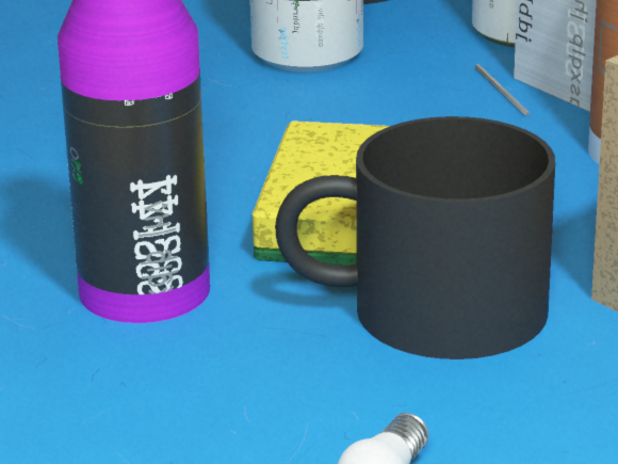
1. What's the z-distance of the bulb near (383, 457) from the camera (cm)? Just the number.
73.4
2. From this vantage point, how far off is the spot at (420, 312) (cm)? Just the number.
83.7
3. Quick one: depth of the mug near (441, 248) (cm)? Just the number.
82
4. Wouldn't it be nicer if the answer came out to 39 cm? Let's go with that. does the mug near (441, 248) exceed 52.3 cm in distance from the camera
Yes
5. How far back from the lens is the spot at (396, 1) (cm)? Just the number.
123.6
